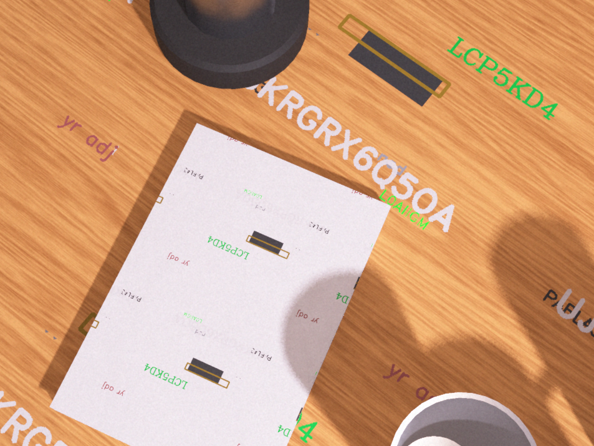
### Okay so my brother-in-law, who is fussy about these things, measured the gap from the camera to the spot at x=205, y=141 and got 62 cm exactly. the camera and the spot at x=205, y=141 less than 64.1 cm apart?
yes

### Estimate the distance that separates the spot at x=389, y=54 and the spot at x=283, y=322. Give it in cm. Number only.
20.1

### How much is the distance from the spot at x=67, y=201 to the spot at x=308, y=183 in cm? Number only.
15.5

